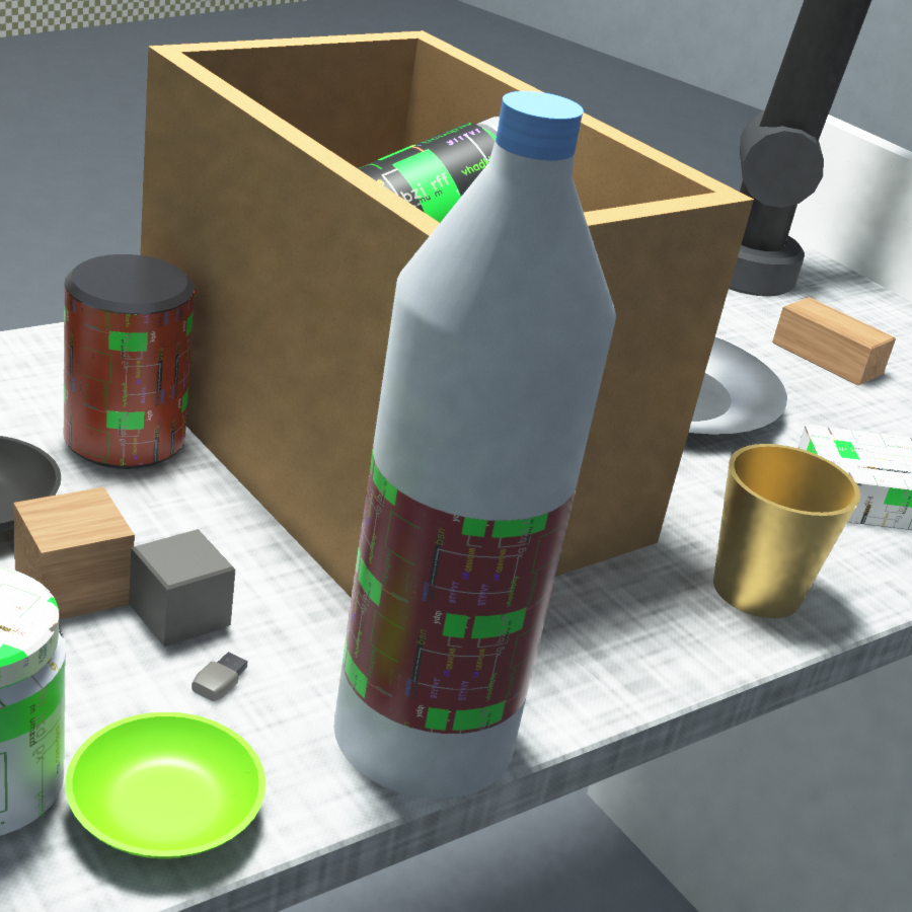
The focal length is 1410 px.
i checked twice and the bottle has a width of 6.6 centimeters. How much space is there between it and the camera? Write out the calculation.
Actual span ≈ 6.6 cm (as stated)
Opposite edges: (376, 427), (581, 461)
Apparent span = √((581 - 376)² + (461 - 427)²) = 208 px
Distance = focal length · actual span / apparent span = 1410 · 6.6 / 208 = 44.7 cm
